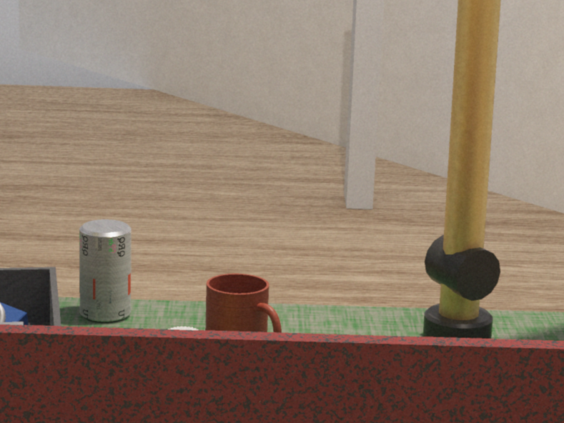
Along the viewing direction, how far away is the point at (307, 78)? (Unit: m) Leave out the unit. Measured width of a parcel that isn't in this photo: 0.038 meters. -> 5.7
